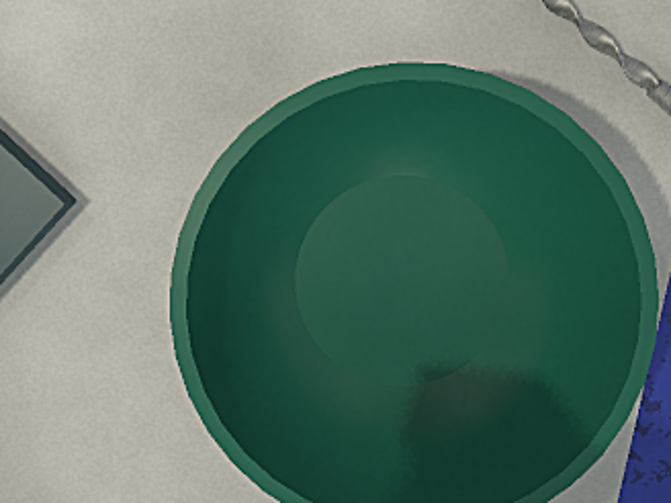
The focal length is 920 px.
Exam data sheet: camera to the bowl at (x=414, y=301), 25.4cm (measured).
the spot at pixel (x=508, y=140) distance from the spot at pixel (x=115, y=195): 10.9cm
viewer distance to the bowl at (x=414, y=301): 25.4cm
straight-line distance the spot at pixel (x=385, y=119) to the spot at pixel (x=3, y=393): 13.6cm
